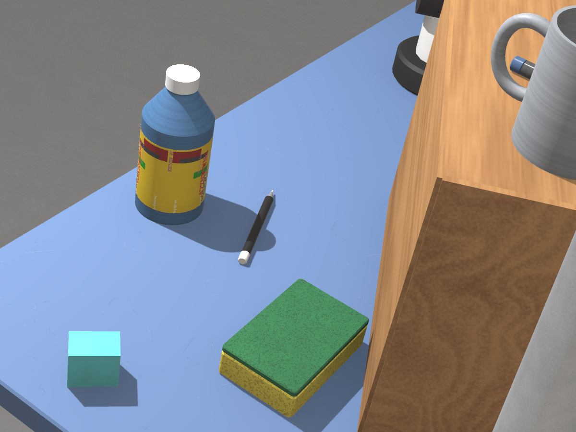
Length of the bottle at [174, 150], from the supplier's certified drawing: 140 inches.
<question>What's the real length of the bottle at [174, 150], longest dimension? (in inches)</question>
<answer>140 inches can't be right. It looks like about 6.1 inches.</answer>
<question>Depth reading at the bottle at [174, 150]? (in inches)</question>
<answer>35.7 inches.</answer>
